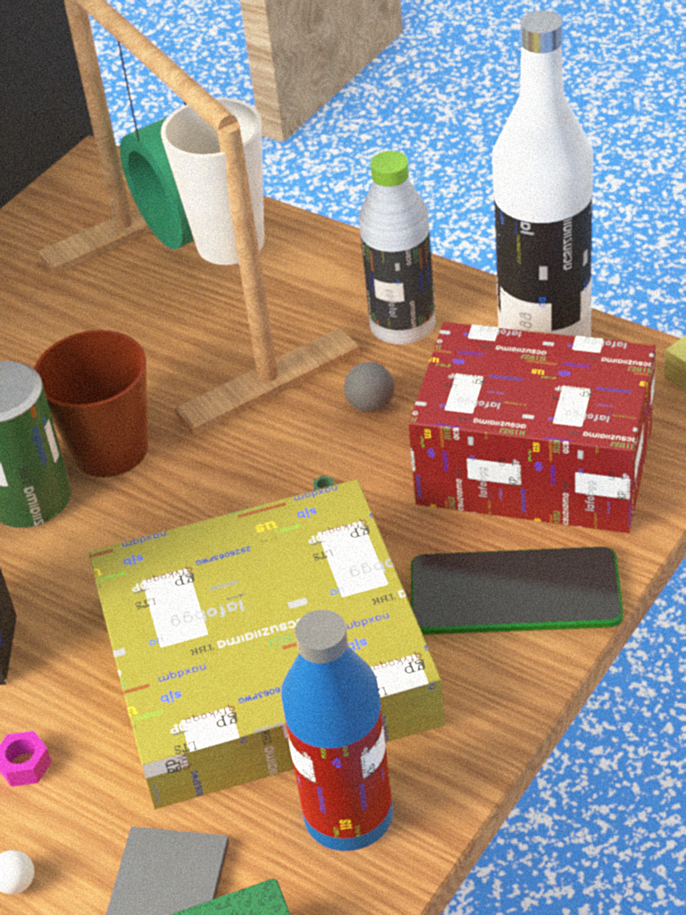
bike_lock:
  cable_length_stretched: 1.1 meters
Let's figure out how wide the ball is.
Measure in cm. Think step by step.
Depth: about 143.3 cm
Opposite edges: (351, 404), (386, 369)
Apparent span = sqrt((386 - 351)^2 + (404 - 369)^2) = 49 px
Focal length: about 1800 px
Actual span = depth * apparent span / focal length = 143.3 * 49 / 1800 = 3.9 cm
